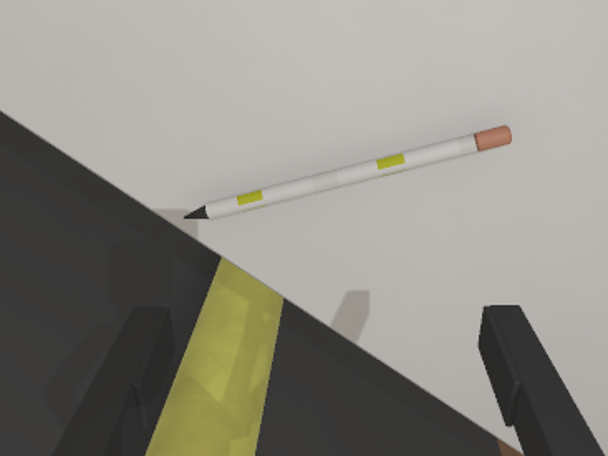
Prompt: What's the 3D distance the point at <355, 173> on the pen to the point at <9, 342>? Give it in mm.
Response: It's about 424 millimeters.

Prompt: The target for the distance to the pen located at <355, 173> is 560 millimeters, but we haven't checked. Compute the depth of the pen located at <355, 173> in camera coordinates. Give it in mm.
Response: It's roughly 209 millimeters from the lens.

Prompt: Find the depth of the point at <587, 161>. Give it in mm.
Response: That's 207 millimeters.

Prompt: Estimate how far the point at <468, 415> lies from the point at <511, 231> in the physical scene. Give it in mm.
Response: The distance is about 100 millimeters.

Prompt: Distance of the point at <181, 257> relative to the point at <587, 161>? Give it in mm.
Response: Estimated: 597 millimeters.

